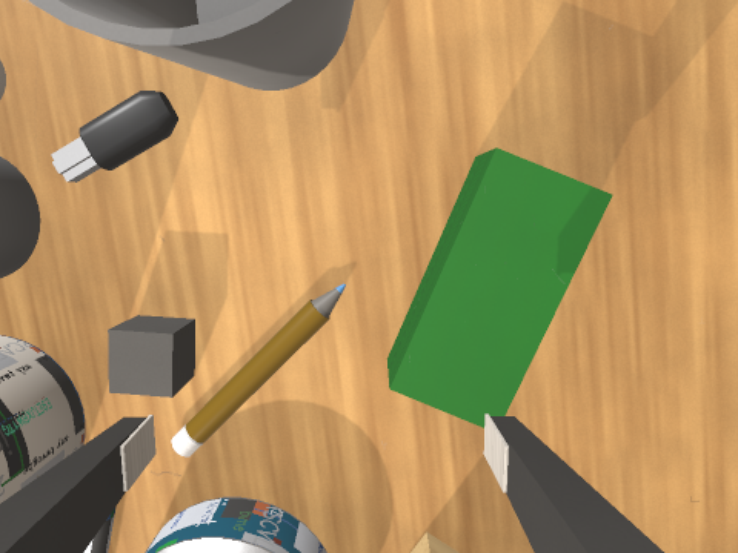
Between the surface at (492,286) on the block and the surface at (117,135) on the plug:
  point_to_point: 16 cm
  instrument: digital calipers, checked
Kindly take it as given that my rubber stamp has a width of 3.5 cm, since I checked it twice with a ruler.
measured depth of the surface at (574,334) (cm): 23.1
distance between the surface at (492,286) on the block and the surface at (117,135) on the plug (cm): 16
